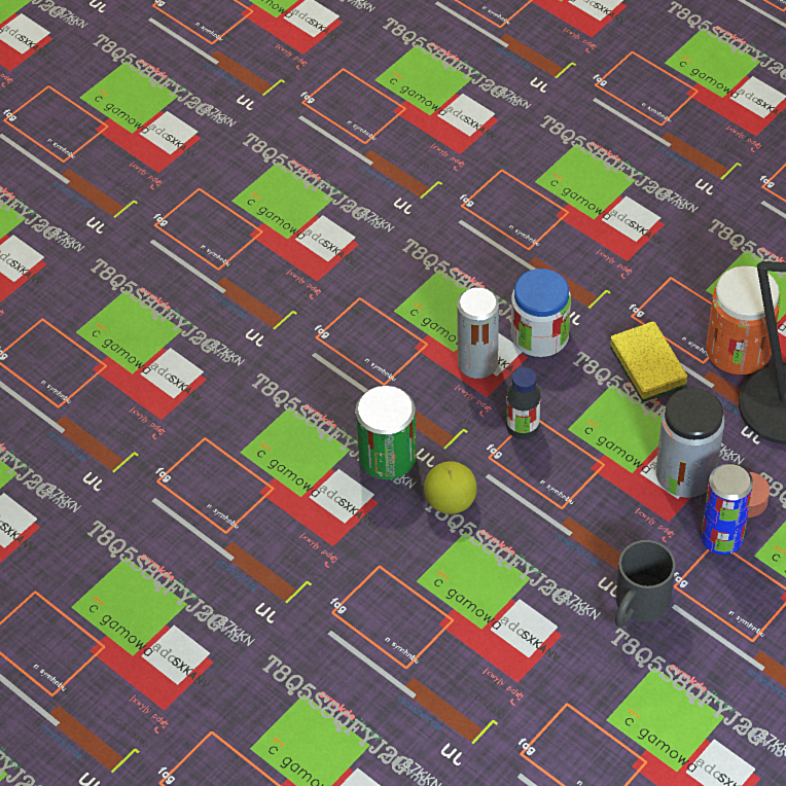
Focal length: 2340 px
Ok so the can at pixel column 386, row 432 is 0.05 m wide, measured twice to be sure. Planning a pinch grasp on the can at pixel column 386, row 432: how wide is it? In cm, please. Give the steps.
Physical size = 5.0 cm (your figure)
Answer: 5.0 cm
